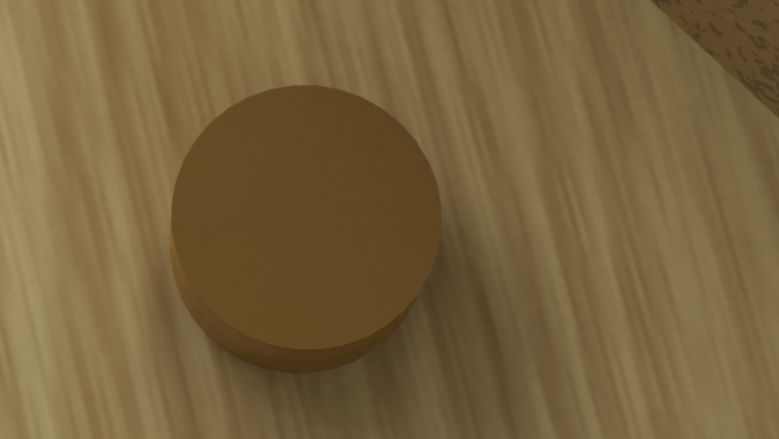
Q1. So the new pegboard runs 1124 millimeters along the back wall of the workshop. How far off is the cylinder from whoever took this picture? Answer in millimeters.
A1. Its depth is about 470 millimeters.

